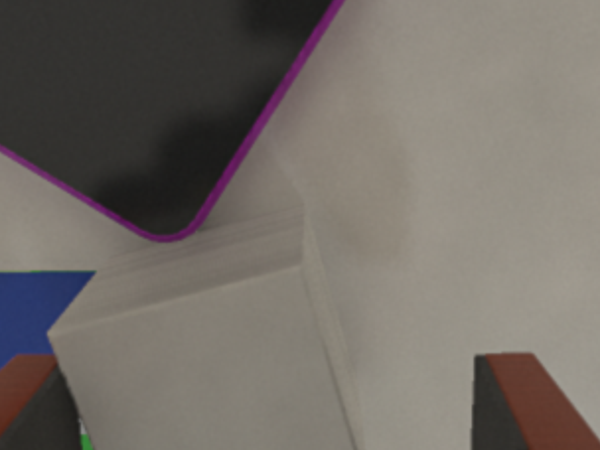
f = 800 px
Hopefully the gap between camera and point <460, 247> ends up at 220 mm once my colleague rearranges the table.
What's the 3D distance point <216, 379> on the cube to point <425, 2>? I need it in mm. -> 86 mm
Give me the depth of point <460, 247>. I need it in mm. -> 177 mm
